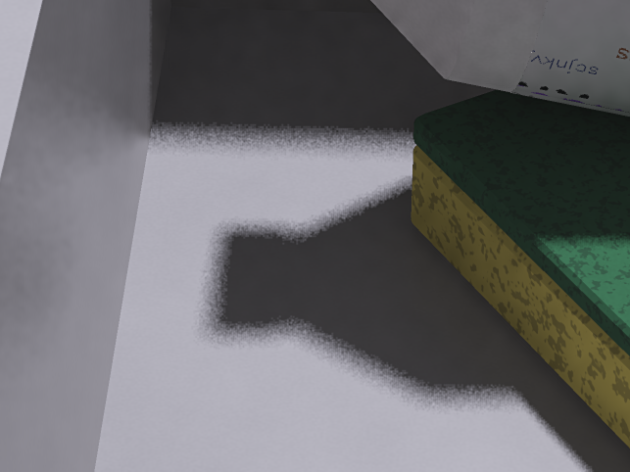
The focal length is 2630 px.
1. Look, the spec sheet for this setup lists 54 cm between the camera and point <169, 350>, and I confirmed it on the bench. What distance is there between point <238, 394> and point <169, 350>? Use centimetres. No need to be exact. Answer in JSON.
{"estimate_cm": 2}
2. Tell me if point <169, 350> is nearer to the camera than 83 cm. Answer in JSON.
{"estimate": true}
